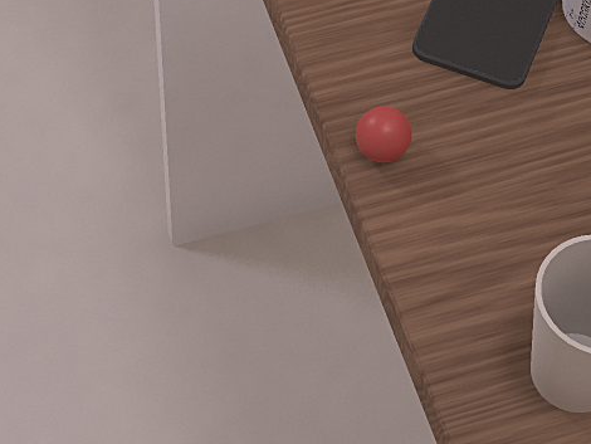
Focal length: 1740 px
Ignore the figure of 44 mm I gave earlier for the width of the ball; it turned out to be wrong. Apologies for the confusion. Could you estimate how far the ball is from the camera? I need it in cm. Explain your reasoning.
Actual span ≈ 3.4 cm
Endpoints: (364, 154), (403, 114)
Span in pixels = √((403 − 364)² + (154 − 114)²) = 56 px
Distance = focal length × actual span / span in pixels = 1740 × 3.4 / 56 = 105.6 cm
